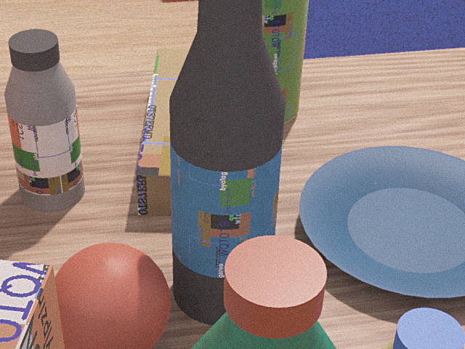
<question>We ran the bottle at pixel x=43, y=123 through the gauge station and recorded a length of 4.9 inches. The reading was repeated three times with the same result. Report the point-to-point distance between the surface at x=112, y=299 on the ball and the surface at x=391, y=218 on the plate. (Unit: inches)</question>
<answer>8.8 inches</answer>
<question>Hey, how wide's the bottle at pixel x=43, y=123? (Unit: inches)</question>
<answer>1.7 inches</answer>
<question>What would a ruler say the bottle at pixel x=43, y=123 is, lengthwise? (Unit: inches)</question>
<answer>4.9 inches</answer>
